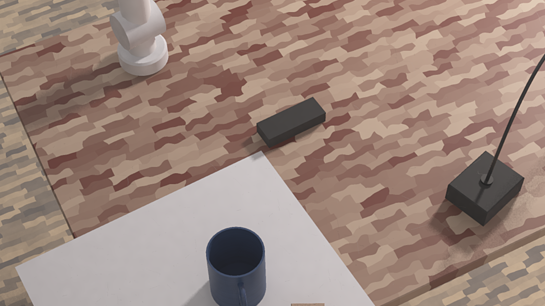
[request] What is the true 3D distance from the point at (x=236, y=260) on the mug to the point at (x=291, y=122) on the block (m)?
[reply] 0.3 metres
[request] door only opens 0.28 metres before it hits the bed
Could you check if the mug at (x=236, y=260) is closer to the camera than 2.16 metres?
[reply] yes
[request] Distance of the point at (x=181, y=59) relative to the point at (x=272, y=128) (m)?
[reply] 0.26 metres
